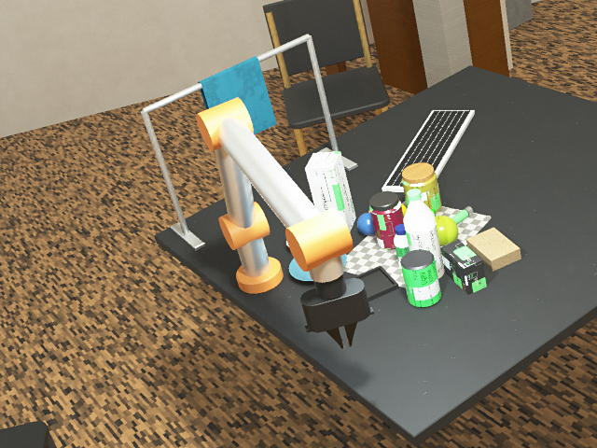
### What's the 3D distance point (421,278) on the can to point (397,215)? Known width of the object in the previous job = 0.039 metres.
0.26 metres

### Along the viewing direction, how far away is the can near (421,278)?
2.05 metres

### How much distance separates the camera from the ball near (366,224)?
2.35 metres

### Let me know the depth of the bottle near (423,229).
2.1 metres

